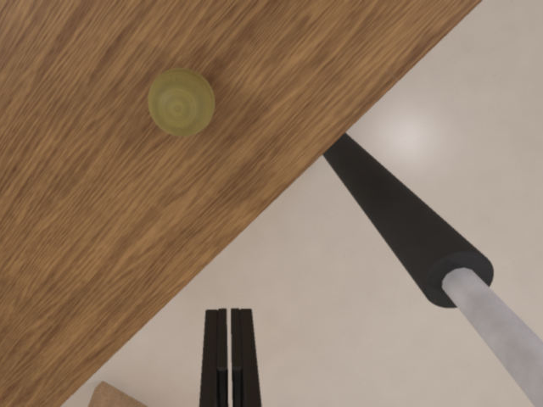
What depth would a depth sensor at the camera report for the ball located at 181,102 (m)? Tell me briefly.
About 0.34 m from the camera.
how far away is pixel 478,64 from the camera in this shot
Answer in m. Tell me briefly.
It's roughly 1.205 m from the lens.
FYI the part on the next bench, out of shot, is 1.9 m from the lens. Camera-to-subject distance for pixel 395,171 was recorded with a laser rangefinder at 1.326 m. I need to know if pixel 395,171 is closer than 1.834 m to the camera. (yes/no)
yes
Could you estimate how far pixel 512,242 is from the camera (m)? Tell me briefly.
That's 1.487 m.
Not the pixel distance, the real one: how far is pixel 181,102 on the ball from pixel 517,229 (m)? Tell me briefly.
I get 1.5 m.
